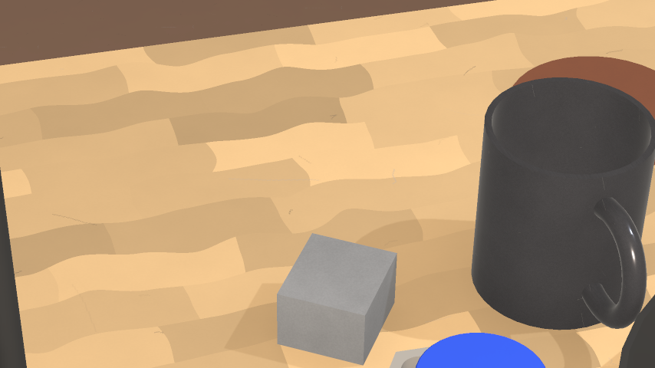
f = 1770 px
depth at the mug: 72.8 centimeters.
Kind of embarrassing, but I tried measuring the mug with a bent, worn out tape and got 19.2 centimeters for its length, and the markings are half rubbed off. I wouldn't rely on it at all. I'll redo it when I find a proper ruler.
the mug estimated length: 10.9 centimeters.
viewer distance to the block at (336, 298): 73.6 centimeters.
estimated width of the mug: 7.1 centimeters.
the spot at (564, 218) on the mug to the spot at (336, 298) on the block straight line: 10 centimeters.
